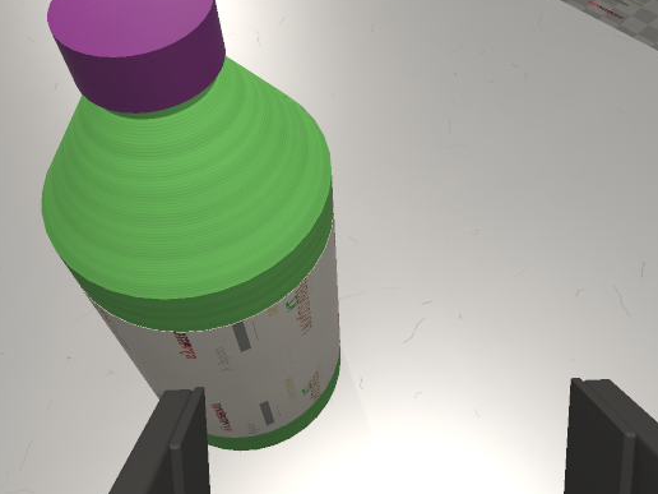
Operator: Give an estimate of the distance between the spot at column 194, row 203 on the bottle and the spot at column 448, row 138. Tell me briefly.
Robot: About 199 mm apart.
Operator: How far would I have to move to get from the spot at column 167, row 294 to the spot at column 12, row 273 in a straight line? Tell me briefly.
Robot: It comes to 168 mm.
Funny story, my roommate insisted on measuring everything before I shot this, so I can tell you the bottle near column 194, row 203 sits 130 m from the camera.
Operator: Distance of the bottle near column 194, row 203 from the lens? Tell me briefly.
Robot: 130 m can't be right. It looks like about 131 mm.
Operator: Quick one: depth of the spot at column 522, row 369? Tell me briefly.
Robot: Depth: 241 mm.
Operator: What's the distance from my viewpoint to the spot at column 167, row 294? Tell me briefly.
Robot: That's 137 mm.
